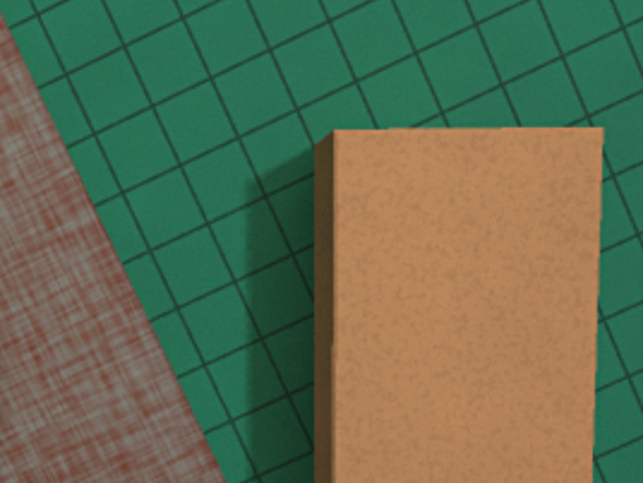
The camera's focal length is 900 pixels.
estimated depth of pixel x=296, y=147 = 274 millimeters
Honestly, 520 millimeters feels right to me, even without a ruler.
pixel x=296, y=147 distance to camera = 274 millimeters
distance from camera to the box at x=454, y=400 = 221 millimeters
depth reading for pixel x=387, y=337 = 219 millimeters
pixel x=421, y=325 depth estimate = 219 millimeters
